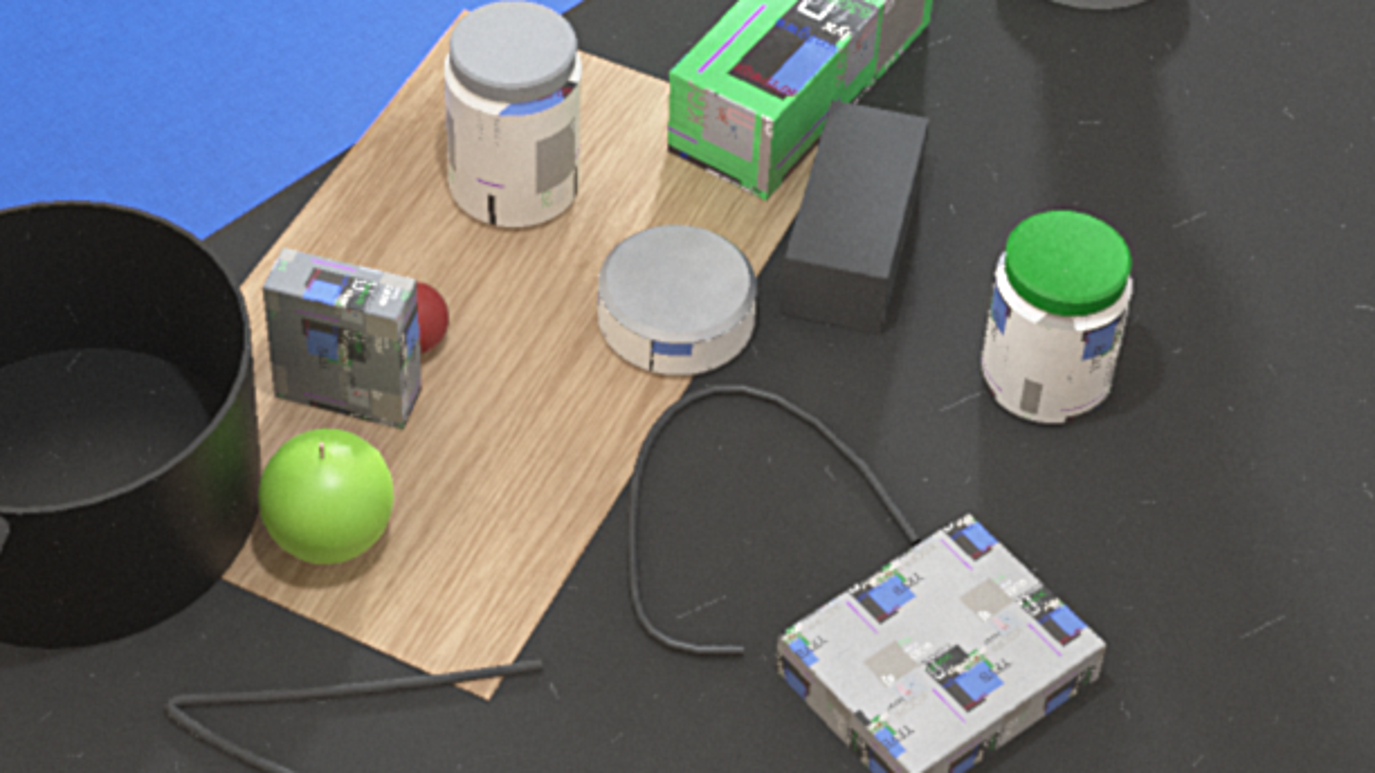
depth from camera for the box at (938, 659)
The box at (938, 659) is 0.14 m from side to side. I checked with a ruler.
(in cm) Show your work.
Physical size = 14.0 cm (from the question)
Opposite edges: (835, 729), (1041, 584)
Size in the image = √((1041 − 835)² + (729 − 584)²) = 252 px
Focal length ≈ 2770 px
Distance = focal length × physical size ÷ size in the image = 2770 × 14.0 ÷ 252 = 153.9 cm
